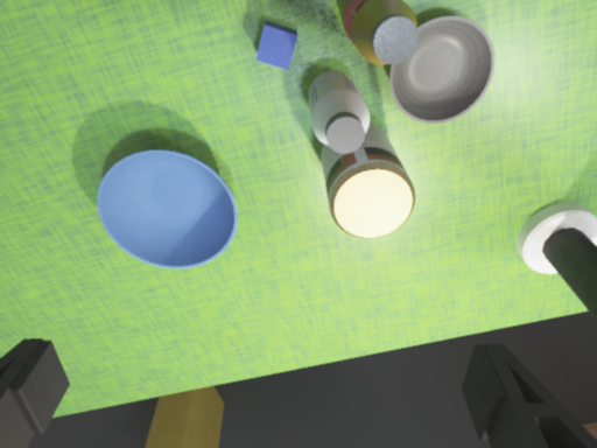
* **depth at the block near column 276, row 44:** 38cm.
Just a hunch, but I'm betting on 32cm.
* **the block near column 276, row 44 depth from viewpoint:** 38cm.
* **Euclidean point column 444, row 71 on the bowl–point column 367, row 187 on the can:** 15cm.
